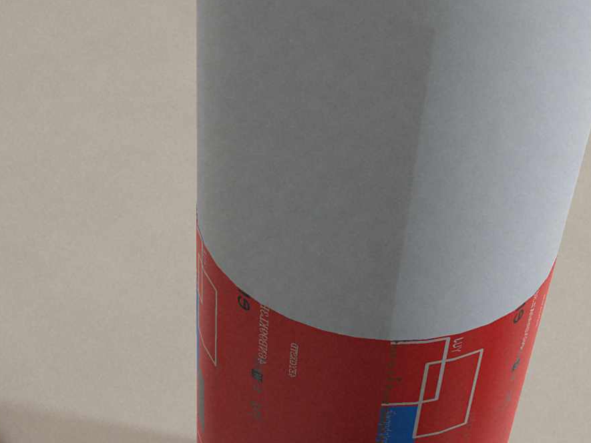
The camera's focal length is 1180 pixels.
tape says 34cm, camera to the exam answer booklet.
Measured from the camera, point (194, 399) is 44cm away.
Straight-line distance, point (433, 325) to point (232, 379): 5.7cm.
